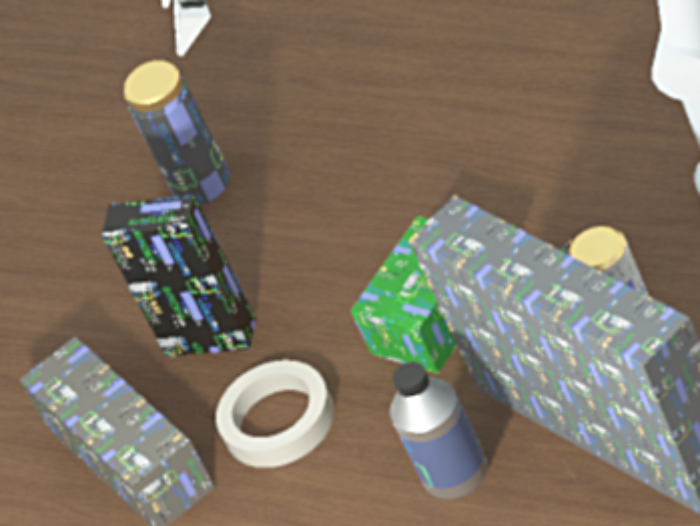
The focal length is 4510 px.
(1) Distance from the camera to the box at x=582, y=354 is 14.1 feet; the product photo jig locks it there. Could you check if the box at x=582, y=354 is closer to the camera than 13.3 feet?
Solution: no
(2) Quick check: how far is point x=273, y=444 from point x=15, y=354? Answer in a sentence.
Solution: I get 1.3 feet.
